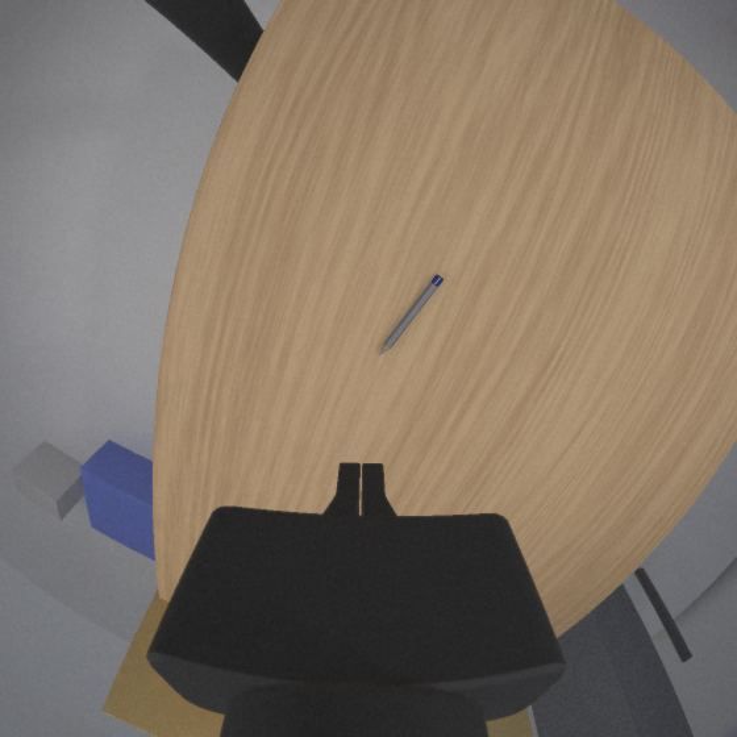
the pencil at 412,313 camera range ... 31.7cm.
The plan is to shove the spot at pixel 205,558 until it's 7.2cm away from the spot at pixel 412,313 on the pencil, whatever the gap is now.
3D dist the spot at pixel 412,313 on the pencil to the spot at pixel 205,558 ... 26.7cm.
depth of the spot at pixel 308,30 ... 22.5cm.
